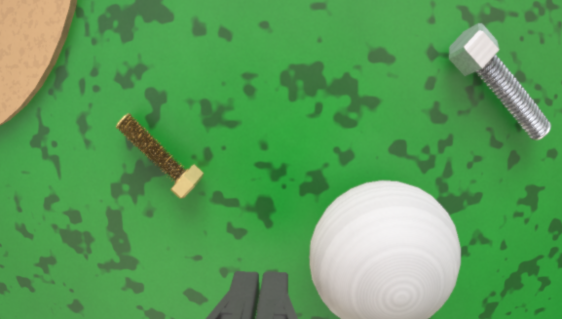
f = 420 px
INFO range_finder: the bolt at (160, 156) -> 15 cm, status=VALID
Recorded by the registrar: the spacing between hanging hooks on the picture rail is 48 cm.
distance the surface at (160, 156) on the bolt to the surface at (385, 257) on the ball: 9 cm
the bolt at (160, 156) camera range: 15 cm
